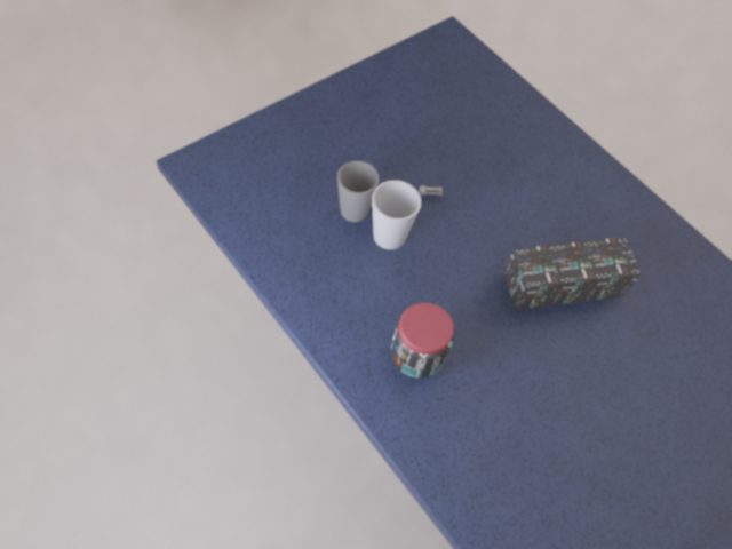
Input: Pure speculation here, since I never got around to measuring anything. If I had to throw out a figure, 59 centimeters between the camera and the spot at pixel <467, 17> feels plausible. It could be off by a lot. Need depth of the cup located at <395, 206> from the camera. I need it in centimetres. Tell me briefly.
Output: About 121.9 centimeters.
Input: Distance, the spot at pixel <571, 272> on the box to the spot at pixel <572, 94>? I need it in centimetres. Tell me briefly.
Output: I'd say 153.4 centimeters.
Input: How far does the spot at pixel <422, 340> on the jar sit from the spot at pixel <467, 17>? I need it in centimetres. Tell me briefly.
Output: It's about 194 centimeters.
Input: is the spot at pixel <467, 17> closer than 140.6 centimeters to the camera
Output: no
